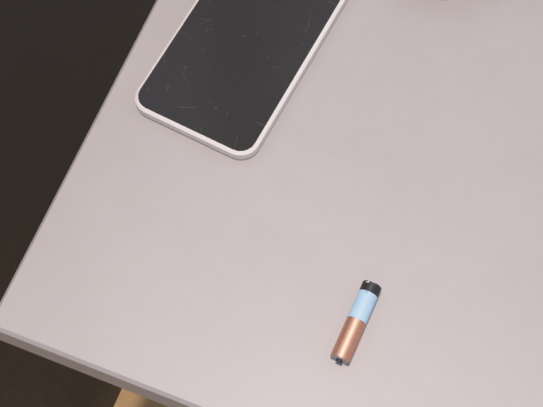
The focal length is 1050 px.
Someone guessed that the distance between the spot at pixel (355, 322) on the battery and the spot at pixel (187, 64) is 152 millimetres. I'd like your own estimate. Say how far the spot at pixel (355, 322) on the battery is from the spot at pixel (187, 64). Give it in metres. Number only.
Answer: 0.179
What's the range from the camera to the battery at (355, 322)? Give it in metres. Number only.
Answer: 0.534
